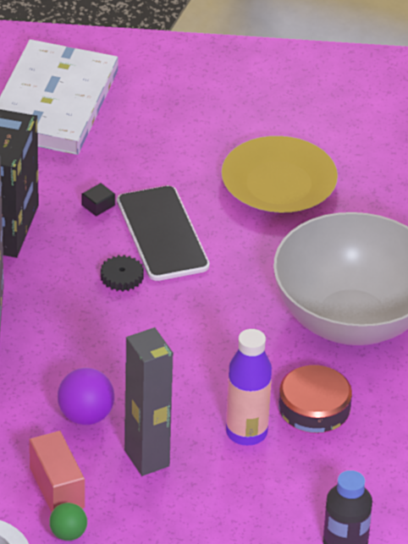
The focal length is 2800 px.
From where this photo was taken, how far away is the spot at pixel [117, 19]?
Around 5.13 metres.

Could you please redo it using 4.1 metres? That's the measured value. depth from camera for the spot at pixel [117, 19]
4.1 metres.

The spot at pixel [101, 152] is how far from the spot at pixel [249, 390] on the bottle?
Around 0.44 metres.

